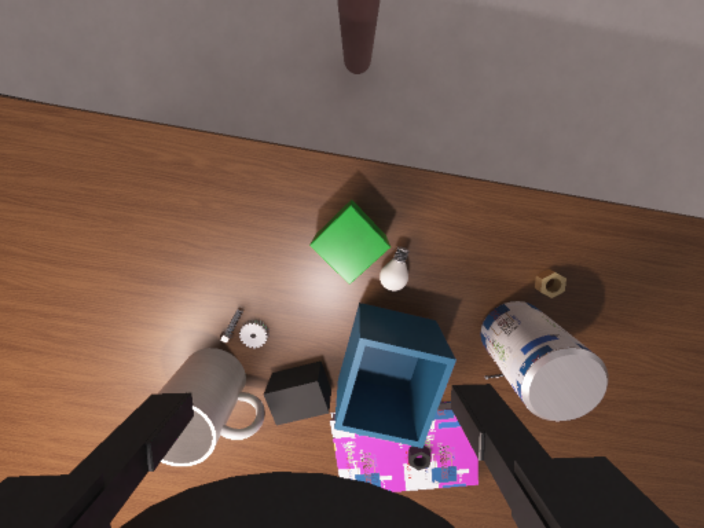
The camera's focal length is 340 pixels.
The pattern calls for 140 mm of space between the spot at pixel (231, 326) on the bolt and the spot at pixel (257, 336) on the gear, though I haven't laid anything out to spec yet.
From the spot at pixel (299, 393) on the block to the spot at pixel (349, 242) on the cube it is 184 mm.
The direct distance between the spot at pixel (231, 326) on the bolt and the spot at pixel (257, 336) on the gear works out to 31 mm.
